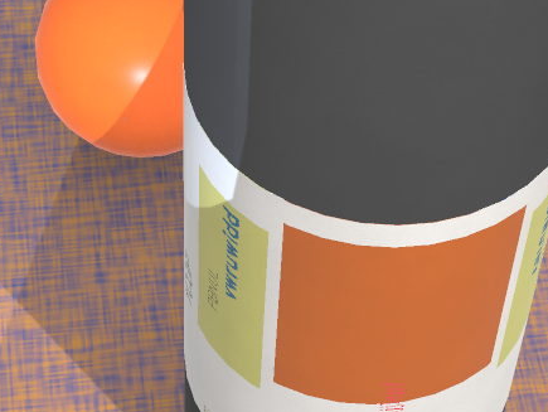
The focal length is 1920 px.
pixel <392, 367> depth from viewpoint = 44.1 centimeters.
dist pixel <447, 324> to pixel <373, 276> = 2.9 centimeters.
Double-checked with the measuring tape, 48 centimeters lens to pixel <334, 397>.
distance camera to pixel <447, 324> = 45.9 centimeters.
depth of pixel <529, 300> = 49.4 centimeters.
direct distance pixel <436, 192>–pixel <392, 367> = 6.9 centimeters.
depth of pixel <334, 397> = 48 centimeters.
